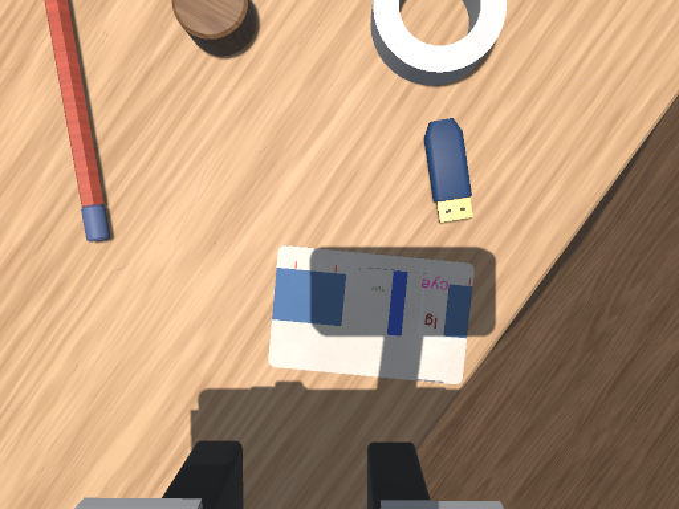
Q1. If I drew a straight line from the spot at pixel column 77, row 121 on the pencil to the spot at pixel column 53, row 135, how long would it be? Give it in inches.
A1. 0.7 in.

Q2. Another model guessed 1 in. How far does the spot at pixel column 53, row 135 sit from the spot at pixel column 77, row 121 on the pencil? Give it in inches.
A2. 0.7 in.

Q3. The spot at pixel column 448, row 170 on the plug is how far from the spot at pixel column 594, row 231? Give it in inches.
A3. 31.4 in.

